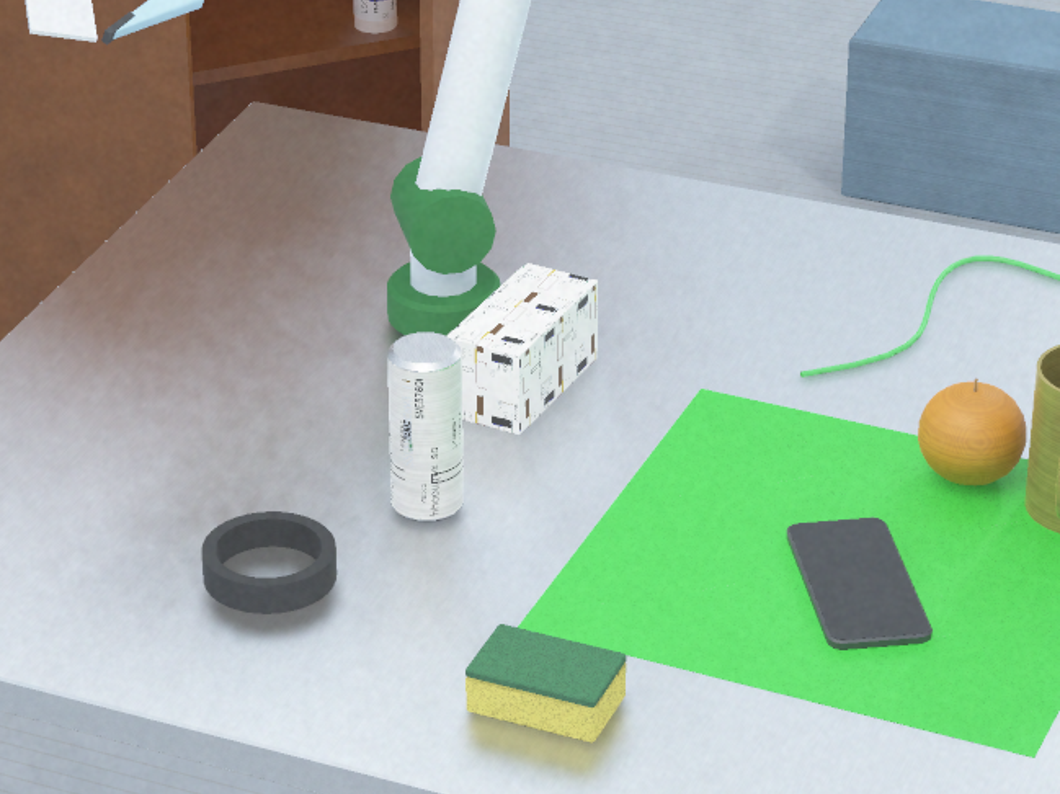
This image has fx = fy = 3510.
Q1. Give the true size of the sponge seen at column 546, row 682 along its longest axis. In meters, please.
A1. It measures roughly 0.1 metres.

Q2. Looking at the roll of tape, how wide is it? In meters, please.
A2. I'd estimate 0.09 metres.

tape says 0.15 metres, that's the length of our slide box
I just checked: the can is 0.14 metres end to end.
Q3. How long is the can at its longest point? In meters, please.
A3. 0.14 metres end to end.

